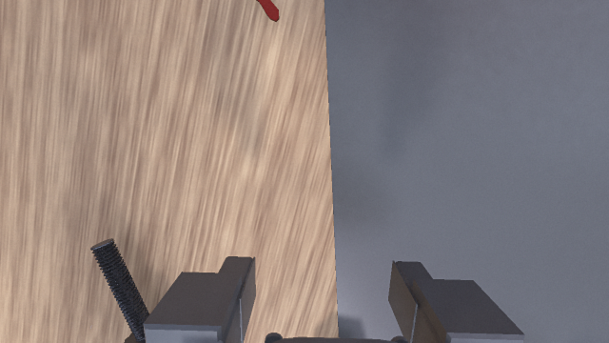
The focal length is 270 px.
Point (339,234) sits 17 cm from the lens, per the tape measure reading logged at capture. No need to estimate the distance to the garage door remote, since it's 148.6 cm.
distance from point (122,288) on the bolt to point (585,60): 29.1 cm.
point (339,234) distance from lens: 17 cm.
